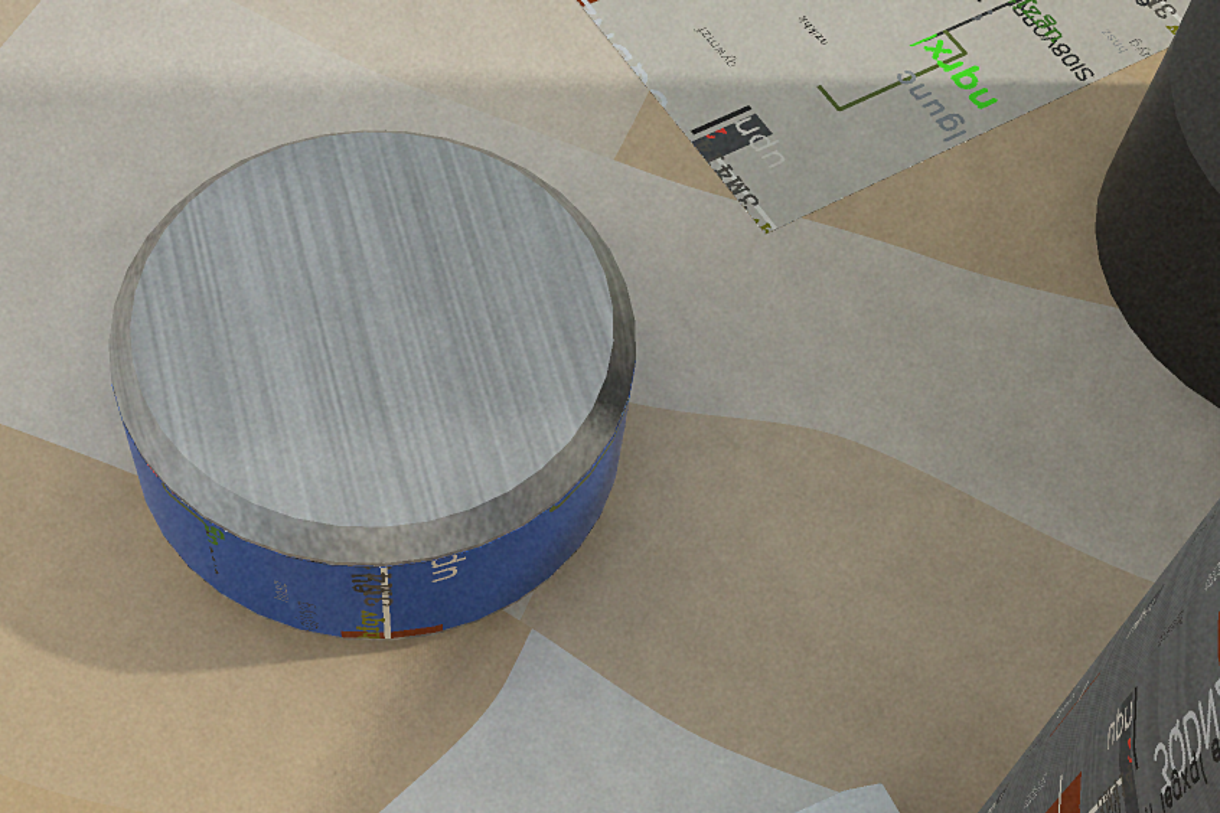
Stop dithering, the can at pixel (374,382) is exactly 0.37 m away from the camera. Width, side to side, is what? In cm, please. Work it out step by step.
Depth = 37.0 cm, as given
Endpoints: (109, 341), (623, 426)
Size in the image = √((623 − 109)² + (426 − 341)²) = 521 px
Focal length ≈ 1780 px
Physical size = depth × size in the image / focal length = 37.0 × 521 / 1780 = 10.8 cm
